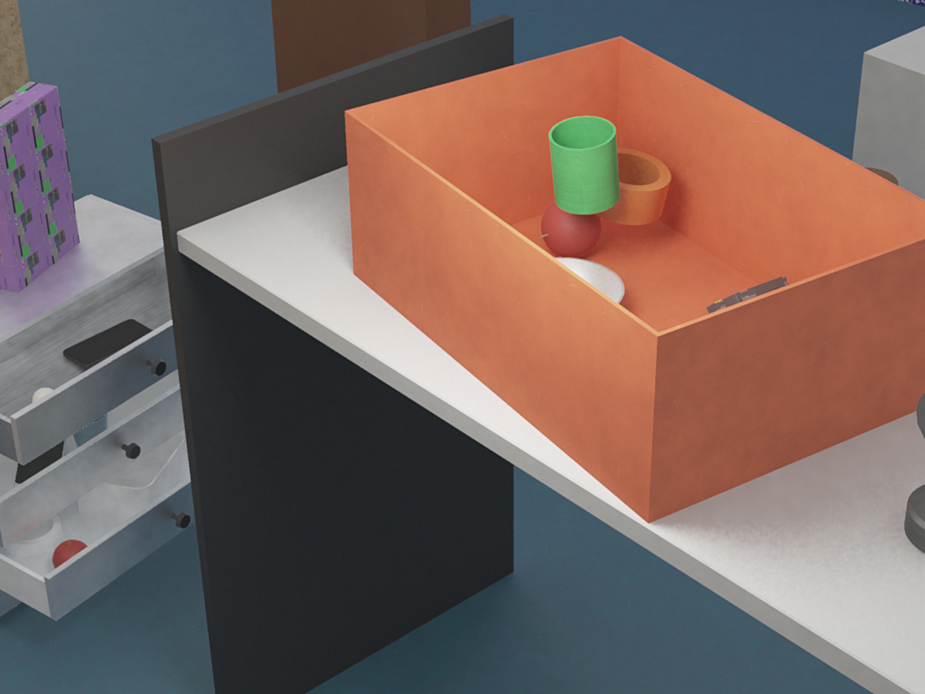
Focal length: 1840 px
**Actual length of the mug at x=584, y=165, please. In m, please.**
It comes to about 0.12 meters.

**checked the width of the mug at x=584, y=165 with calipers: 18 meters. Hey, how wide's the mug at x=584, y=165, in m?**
About 0.08 meters, going by the photo. Is 18 meters a typo?

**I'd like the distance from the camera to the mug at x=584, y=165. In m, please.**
Approximately 2.11 meters.

